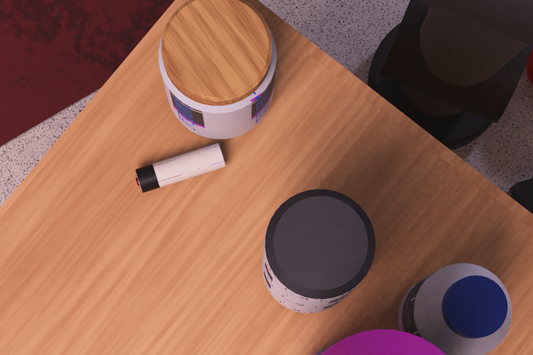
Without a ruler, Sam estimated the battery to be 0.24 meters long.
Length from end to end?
0.051 meters

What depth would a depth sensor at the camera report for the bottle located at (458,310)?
0.658 meters

